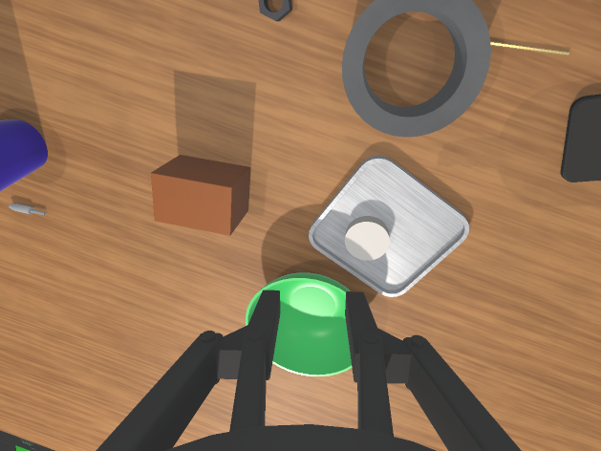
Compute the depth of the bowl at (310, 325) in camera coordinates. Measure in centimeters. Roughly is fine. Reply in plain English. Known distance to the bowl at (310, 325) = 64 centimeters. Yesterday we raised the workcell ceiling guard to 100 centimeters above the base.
The bowl at (310, 325) has a depth from the camera of 64 centimeters.
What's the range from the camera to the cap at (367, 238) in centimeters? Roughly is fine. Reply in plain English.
The depth of the cap at (367, 238) is 53 centimeters.
